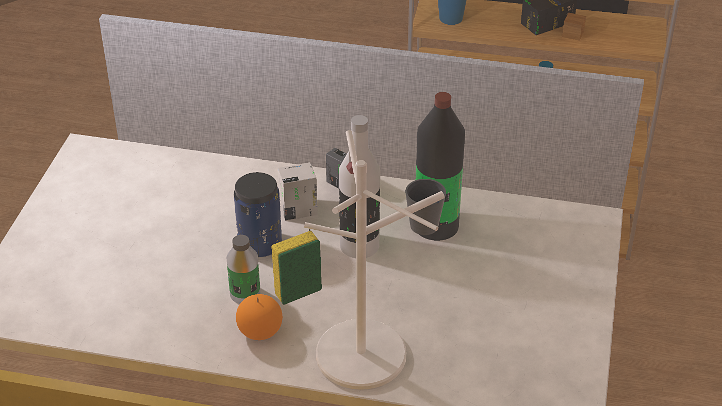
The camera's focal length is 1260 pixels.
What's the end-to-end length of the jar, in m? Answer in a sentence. I'd say 0.16 m.
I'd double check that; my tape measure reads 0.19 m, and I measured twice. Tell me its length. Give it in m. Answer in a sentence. That's given as 0.19 m.
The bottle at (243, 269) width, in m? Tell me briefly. 0.07 m
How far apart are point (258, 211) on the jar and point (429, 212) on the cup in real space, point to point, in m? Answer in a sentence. It comes to 0.45 m.
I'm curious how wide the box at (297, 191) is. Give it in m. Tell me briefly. 0.08 m
